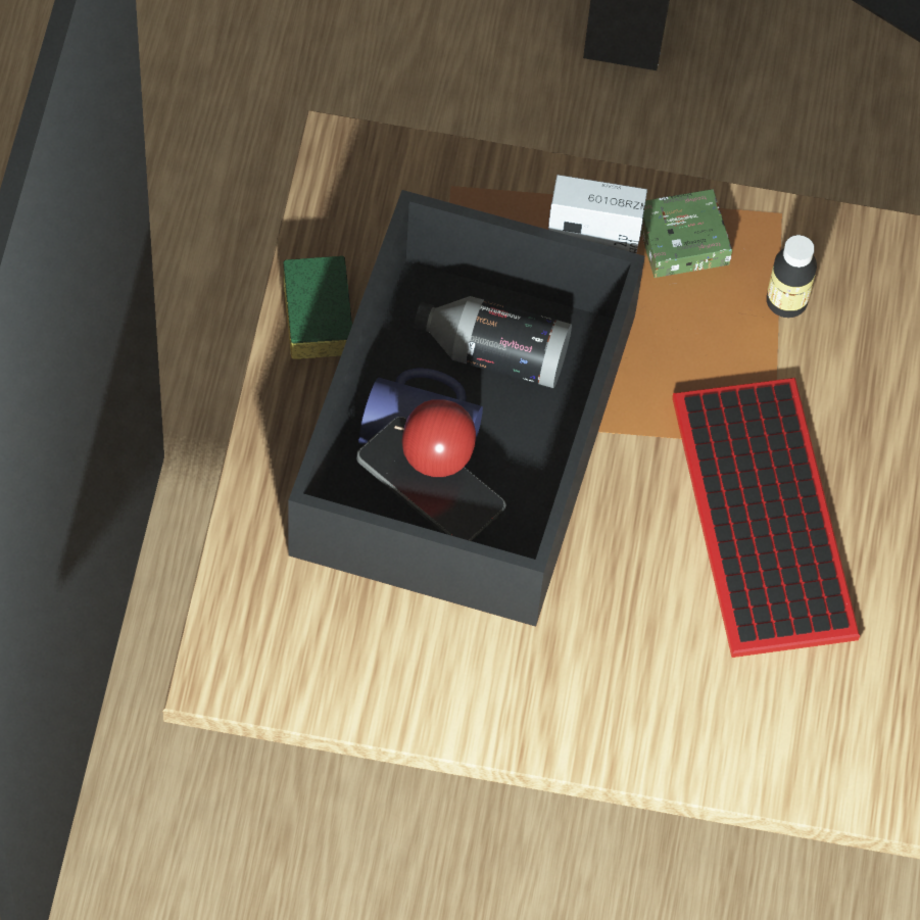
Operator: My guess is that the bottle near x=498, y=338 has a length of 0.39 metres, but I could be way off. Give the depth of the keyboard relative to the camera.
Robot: 3.57 metres
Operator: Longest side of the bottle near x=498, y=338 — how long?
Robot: 0.16 metres
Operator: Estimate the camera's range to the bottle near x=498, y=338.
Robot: 3.61 metres
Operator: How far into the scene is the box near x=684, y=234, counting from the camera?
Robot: 3.72 metres
